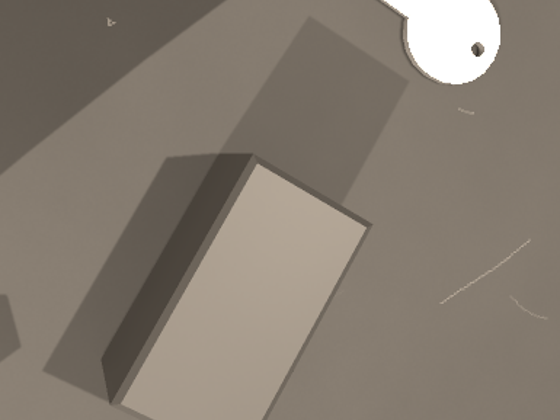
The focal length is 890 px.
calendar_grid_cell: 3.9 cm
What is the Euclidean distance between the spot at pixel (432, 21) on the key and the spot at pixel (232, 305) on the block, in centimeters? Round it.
Around 10 cm.
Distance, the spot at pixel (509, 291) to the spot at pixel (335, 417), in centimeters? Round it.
Around 6 cm.
